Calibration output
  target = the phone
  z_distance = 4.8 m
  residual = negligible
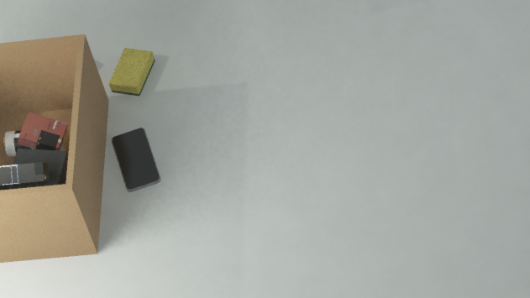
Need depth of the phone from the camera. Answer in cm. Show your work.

Distance = 480.0 cm (given)
No estimate is needed, so the answer is 480.0 cm.
